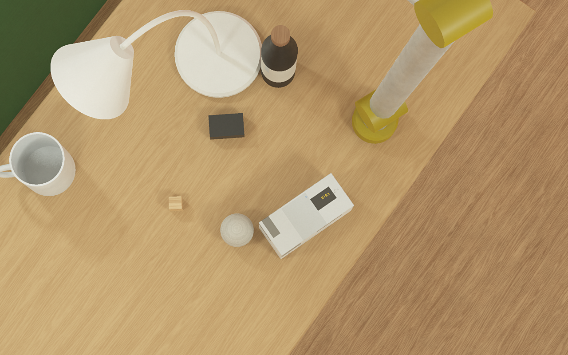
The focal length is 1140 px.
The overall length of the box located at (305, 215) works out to 0.15 m.
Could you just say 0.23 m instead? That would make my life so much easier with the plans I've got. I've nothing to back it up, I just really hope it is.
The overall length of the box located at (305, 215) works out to 0.15 m.
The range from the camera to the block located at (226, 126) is 1.96 m.
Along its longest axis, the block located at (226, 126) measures 0.06 m.
